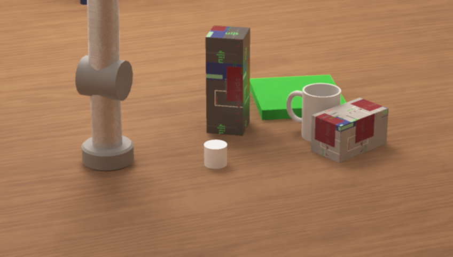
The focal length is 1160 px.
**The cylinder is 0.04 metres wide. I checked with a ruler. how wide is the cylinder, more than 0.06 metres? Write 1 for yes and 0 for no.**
0

